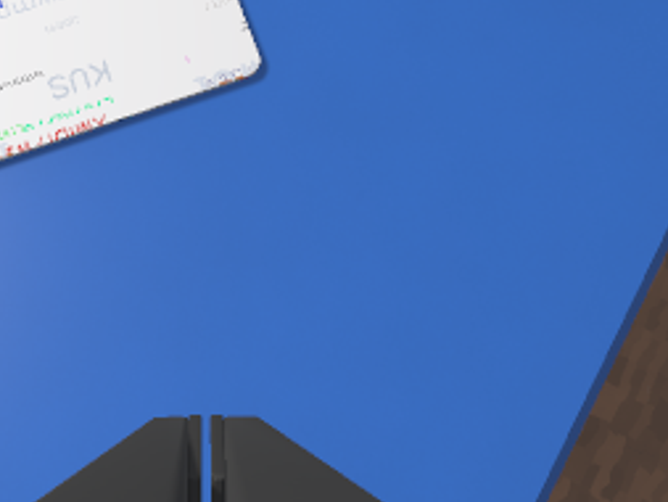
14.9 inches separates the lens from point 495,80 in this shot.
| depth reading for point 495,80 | 14.9 inches. |
